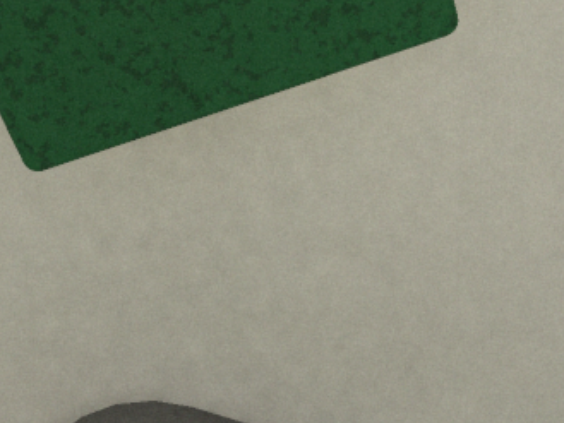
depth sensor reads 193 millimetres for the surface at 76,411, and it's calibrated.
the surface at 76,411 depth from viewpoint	193 millimetres
